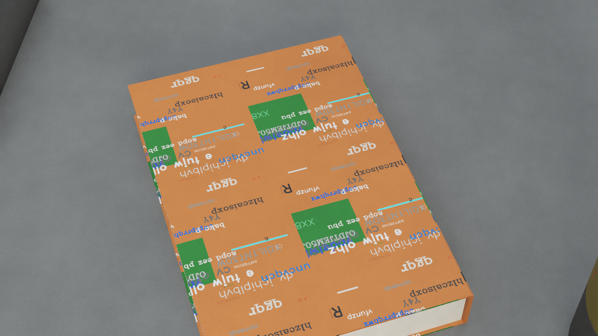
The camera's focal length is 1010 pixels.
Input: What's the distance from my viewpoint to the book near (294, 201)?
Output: Looks like 51.3 cm.
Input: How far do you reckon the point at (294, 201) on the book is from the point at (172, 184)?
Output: Somewhere around 6.3 cm.
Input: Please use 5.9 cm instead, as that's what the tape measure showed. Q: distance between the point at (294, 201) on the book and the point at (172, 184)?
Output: It's 5.9 cm, as stated.
